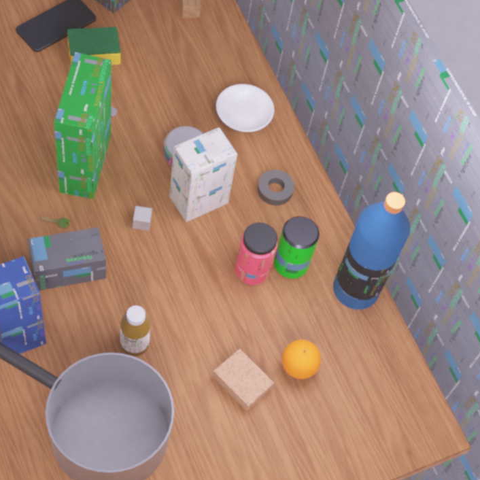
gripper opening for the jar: 6 cm
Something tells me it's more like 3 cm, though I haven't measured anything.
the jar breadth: 6 cm
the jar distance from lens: 186 cm
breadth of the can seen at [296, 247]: 6 cm
